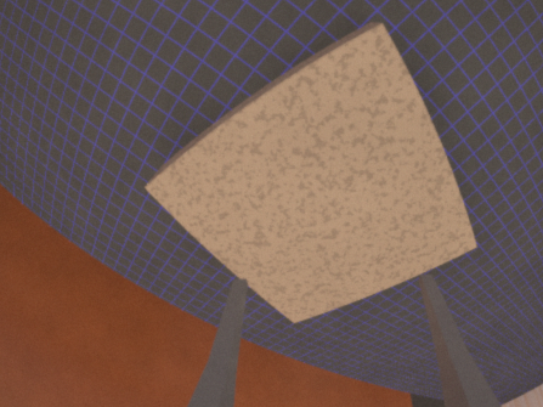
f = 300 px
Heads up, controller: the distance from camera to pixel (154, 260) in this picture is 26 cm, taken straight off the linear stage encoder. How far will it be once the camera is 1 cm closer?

25 cm

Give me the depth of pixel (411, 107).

about 13 cm

